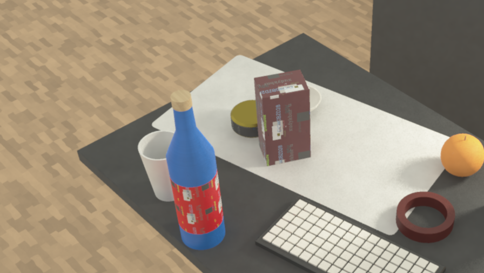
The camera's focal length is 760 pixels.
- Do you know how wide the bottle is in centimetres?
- around 7.4 centimeters
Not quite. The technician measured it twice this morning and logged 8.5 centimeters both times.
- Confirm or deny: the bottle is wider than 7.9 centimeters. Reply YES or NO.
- YES
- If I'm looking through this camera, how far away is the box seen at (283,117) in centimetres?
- around 158.8 centimeters
